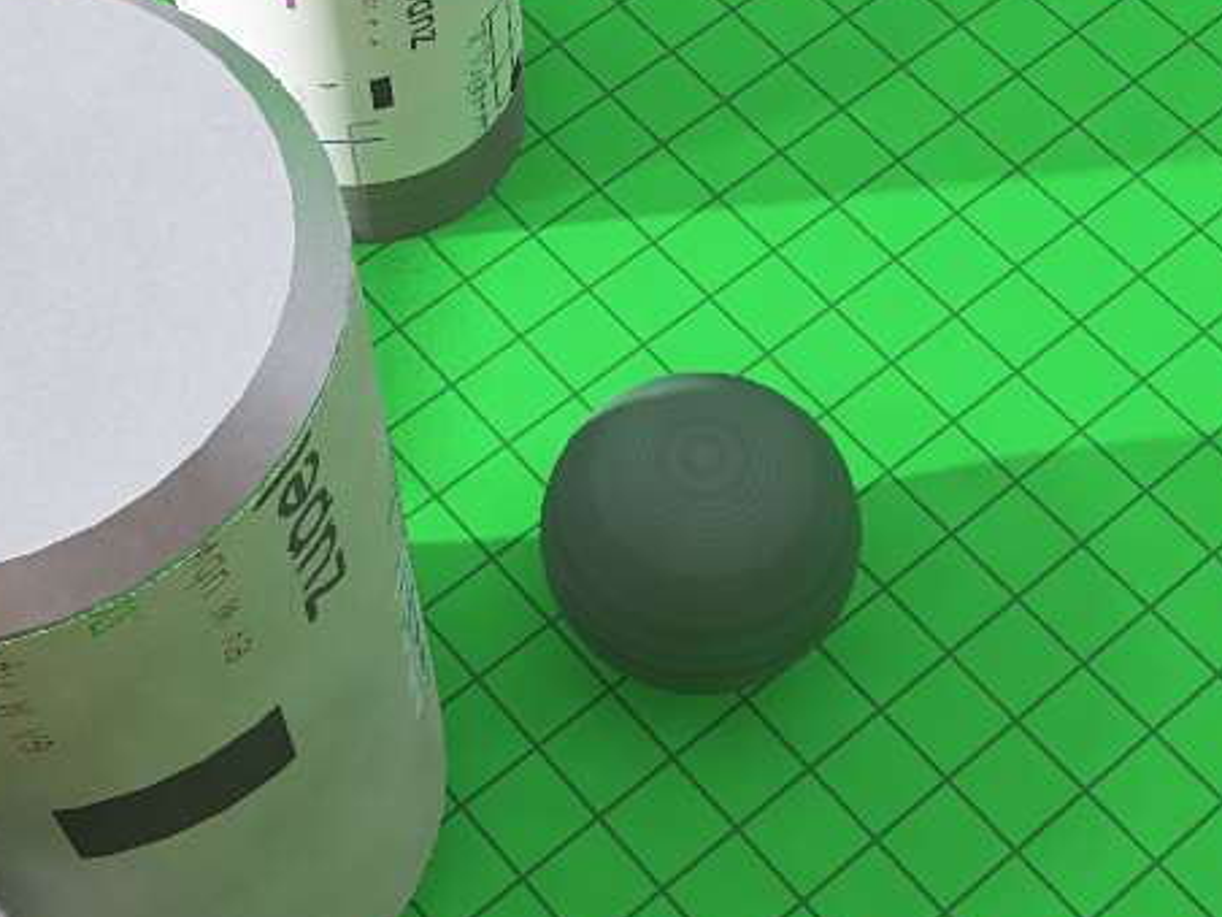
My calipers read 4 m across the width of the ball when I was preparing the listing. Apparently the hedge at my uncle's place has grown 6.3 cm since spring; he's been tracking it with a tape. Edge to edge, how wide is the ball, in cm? 4 m can't be right. It looks like about 4 cm.
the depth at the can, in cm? 18 cm from the camera.
